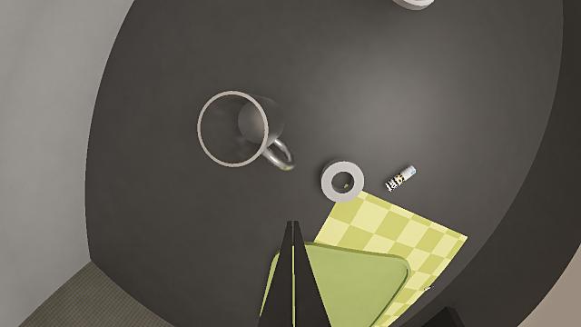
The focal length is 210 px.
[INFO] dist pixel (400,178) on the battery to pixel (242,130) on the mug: 23.7 cm.
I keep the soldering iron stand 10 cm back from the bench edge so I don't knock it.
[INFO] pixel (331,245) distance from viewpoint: 33.3 cm.
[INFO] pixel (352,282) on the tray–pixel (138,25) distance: 62.6 cm.
